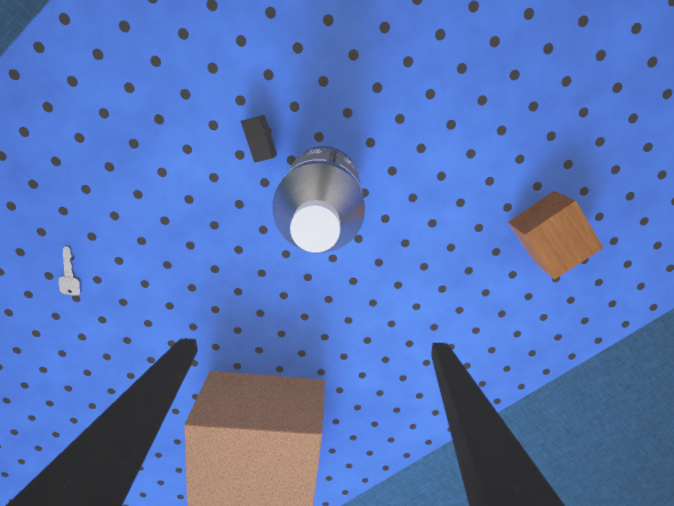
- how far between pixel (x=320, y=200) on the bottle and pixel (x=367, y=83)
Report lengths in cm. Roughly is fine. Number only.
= 15
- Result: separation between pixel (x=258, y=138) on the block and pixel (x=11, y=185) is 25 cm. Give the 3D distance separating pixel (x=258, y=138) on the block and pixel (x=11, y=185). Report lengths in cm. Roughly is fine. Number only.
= 25
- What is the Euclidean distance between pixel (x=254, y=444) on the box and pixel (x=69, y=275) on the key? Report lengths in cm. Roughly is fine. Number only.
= 26
